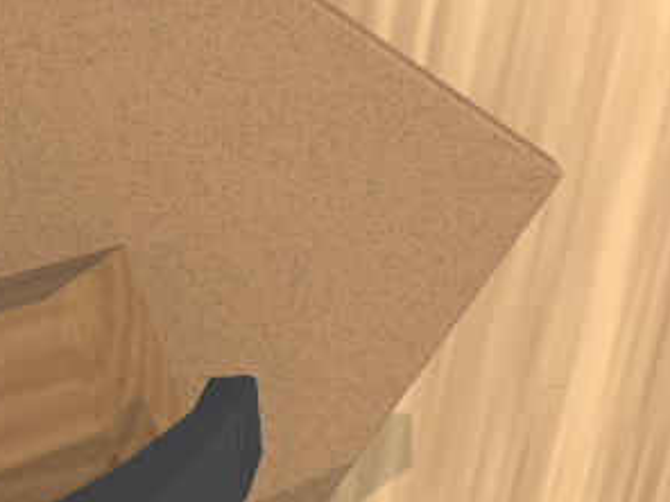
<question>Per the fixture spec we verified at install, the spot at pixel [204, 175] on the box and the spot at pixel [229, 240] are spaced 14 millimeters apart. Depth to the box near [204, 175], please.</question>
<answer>206 millimeters</answer>
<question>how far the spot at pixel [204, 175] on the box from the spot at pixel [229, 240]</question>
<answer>14 millimeters</answer>
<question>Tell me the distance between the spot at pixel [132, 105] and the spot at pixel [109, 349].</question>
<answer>49 millimeters</answer>
